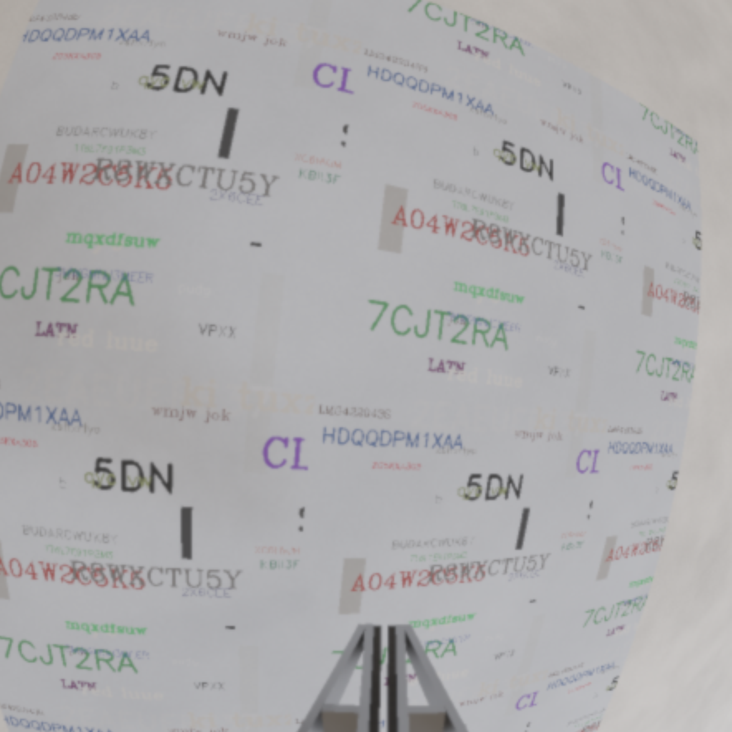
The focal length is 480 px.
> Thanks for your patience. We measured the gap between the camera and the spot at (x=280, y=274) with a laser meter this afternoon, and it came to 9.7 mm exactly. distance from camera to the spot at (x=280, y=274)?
About 9.7 cm, going by the photo. Is 9.7 mm a typo?
